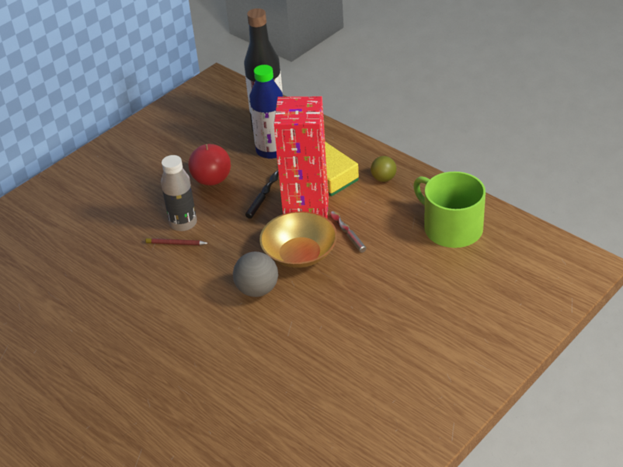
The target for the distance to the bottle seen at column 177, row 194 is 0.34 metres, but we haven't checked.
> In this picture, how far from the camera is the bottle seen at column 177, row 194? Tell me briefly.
About 1.66 metres from the camera.
